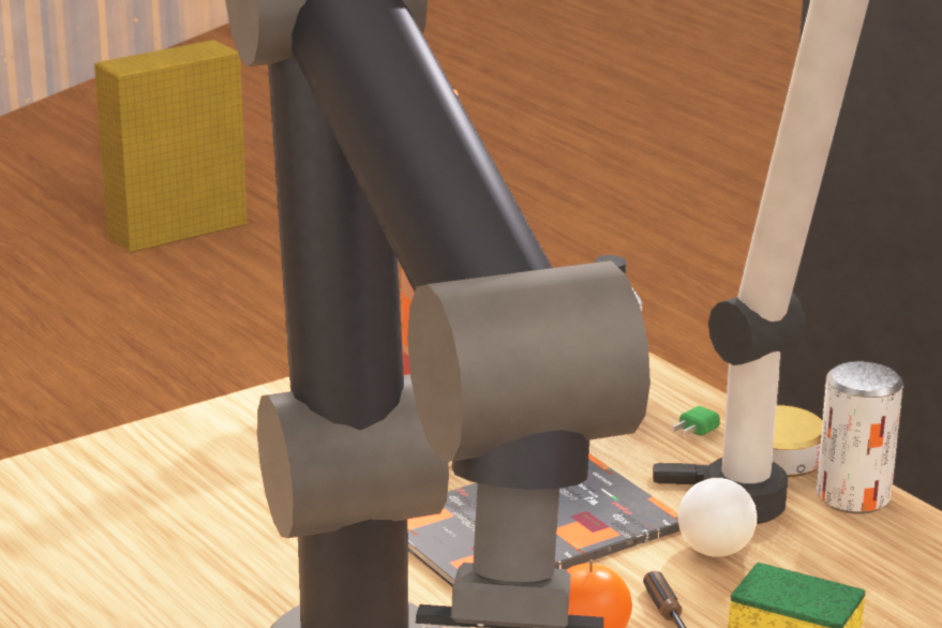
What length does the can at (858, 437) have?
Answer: 13cm.
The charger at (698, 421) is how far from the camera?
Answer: 205cm.
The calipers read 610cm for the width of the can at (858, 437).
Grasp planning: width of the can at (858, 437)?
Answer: It looks closer to 6cm, so I'd double-check that 610cm.
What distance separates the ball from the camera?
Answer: 182cm.
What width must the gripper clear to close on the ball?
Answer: 7cm.
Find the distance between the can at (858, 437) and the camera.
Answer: 189cm.
